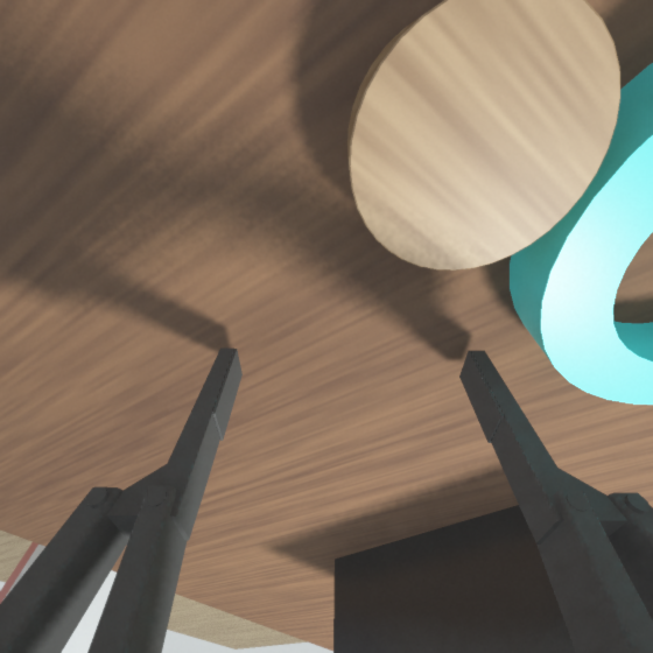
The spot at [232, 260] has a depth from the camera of 4.7 inches.
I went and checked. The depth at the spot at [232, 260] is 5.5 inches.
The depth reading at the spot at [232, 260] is 5.5 inches.
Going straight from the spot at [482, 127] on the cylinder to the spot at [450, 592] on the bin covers 12.2 inches.
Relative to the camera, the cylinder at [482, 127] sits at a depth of 3.3 inches.
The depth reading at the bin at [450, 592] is 10 inches.
